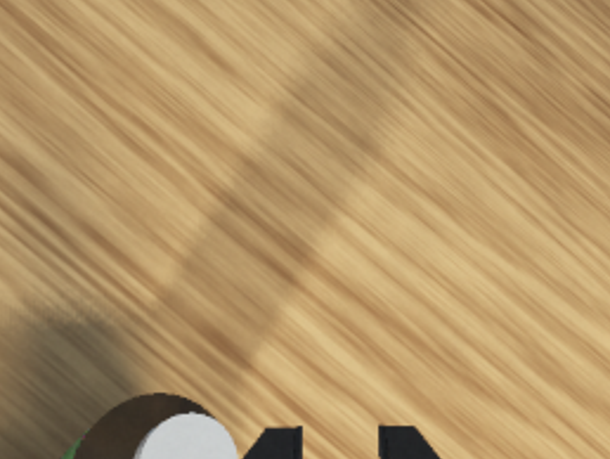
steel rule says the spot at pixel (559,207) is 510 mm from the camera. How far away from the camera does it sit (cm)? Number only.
51
